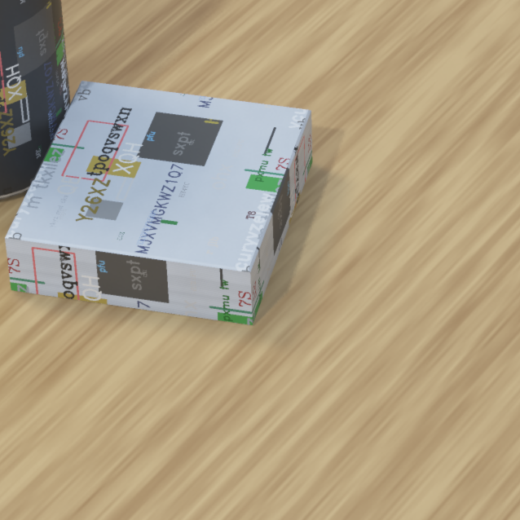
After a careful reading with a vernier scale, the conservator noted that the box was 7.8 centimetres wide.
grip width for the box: 7.8 centimetres
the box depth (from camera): 80.6 centimetres
